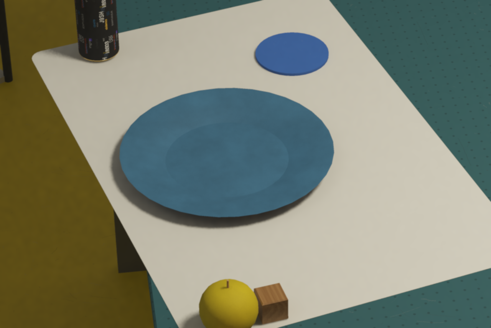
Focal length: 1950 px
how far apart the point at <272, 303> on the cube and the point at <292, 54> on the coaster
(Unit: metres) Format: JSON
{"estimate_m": 0.52}
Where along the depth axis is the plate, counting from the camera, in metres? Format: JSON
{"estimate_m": 2.37}
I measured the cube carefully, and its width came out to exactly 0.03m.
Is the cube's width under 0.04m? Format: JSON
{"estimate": true}
